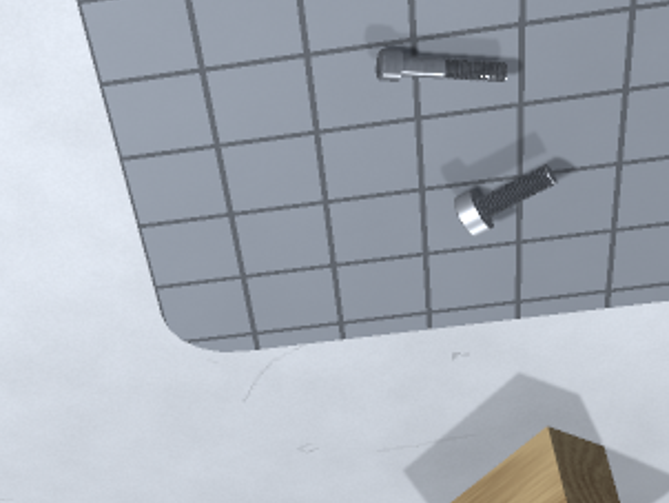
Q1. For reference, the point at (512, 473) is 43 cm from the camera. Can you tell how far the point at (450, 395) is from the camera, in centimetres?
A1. roughly 40.9 cm

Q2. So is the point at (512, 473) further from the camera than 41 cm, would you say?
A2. yes

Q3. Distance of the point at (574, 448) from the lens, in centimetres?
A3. roughly 42.5 cm

